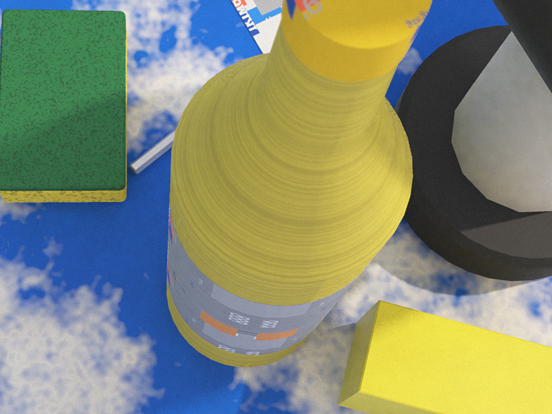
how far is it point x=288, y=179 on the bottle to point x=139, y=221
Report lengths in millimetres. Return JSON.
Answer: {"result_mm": 238}
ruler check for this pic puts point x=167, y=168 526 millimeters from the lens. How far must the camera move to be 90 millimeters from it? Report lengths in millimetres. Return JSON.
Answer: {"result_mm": 436}
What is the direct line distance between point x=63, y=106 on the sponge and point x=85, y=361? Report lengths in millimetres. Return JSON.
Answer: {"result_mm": 123}
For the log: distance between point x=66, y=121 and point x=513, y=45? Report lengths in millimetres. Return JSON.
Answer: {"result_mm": 214}
